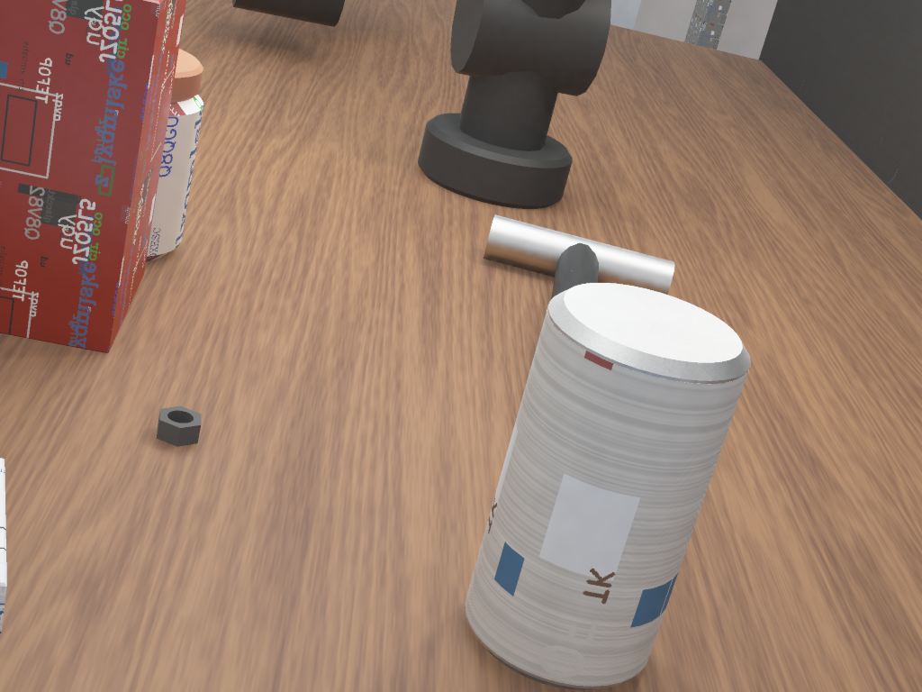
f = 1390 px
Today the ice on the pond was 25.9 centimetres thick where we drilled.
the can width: 6.4 centimetres
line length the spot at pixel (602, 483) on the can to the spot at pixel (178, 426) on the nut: 19.2 centimetres
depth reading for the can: 42.3 centimetres
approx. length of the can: 13.3 centimetres
